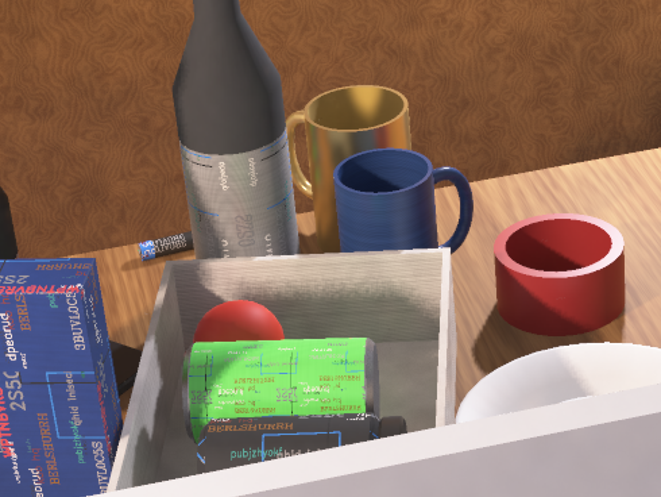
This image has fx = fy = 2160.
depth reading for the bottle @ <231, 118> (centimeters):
147
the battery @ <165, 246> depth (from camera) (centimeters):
167
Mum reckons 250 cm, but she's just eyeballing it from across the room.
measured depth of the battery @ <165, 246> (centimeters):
167
